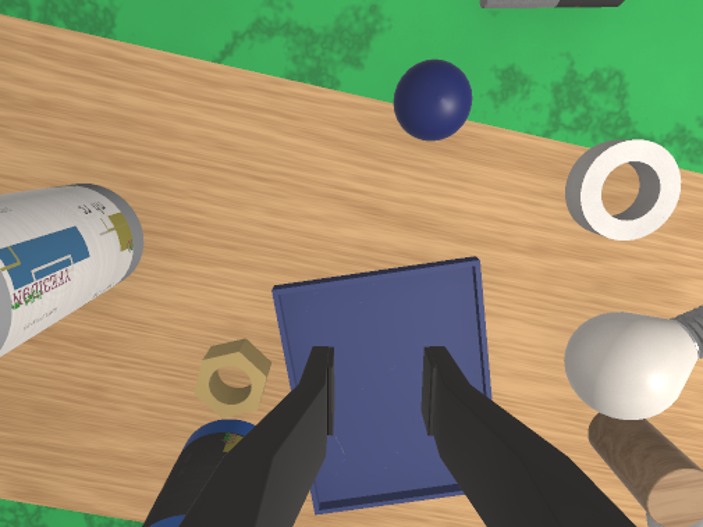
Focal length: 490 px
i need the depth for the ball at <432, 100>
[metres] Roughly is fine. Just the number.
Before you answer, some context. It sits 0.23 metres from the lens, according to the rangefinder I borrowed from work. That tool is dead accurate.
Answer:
0.23
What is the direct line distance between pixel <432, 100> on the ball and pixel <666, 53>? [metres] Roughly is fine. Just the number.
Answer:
0.14
